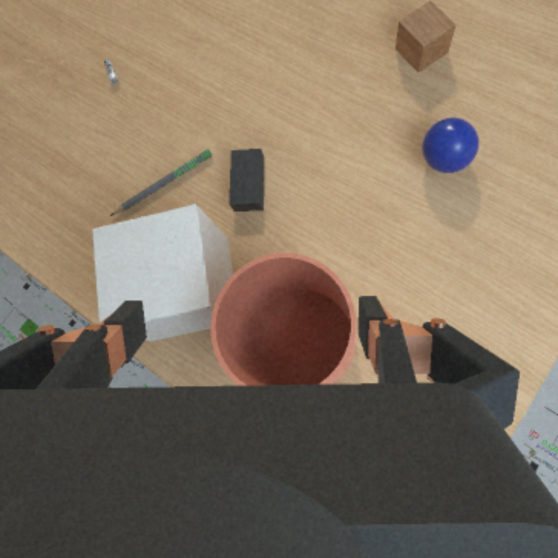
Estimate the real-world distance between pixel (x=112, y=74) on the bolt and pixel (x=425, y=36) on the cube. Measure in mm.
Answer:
293 millimeters
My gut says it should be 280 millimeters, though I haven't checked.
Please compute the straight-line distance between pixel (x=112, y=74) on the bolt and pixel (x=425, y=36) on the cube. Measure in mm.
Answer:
293 millimeters
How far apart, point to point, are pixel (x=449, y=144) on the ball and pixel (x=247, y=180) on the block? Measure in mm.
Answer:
163 millimeters
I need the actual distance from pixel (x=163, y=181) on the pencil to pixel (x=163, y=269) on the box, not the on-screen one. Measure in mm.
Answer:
129 millimeters
